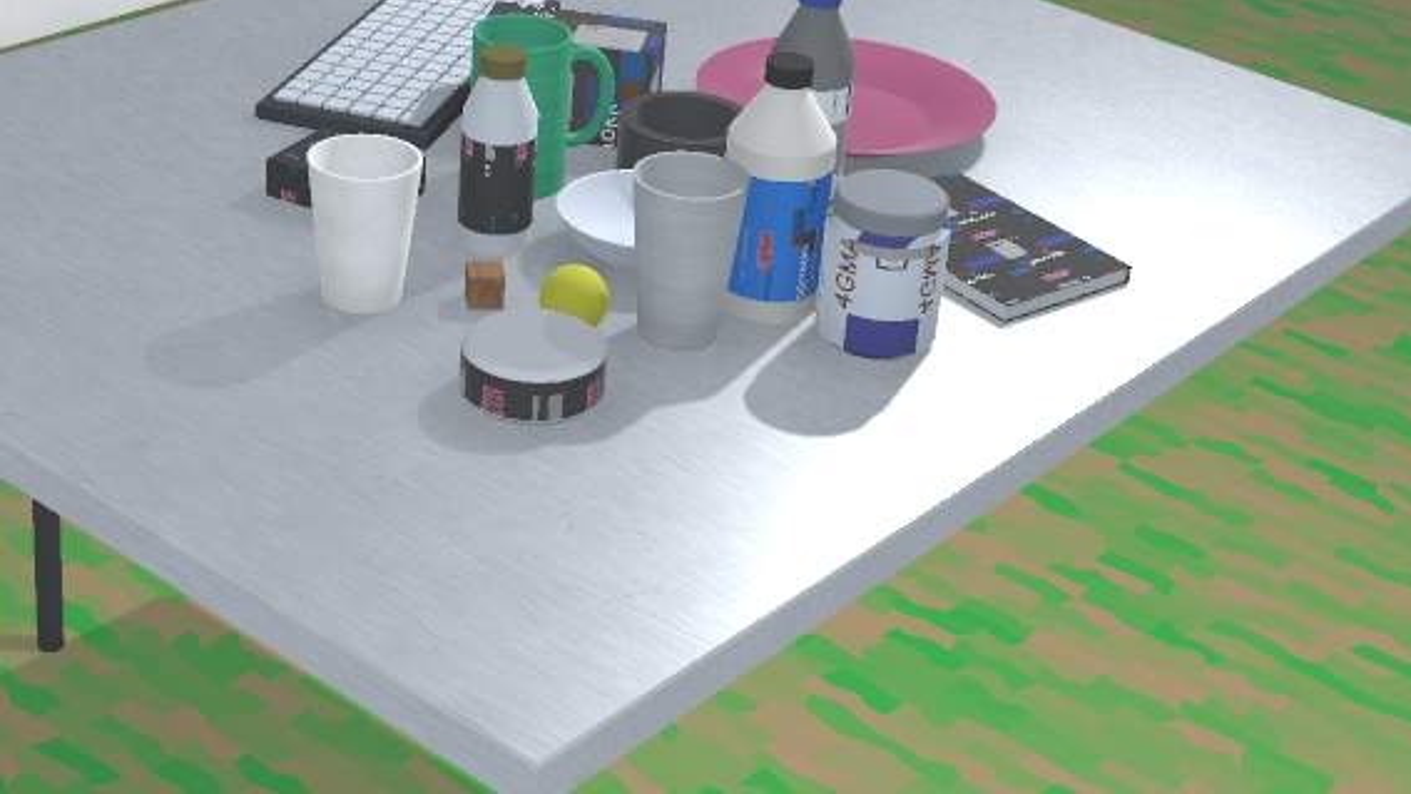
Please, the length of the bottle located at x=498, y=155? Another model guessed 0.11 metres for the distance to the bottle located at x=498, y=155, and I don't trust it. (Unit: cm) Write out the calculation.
Depth ≈ 157.0 cm
Opposite edges: (493, 255), (503, 46)
Apparent span = √((503 − 493)² + (255 − 46)²) = 209 px
Focal length ≈ 2440 px
Real span = depth × apparent span / focal length = 157.0 × 209 / 2440 = 13.4 cm
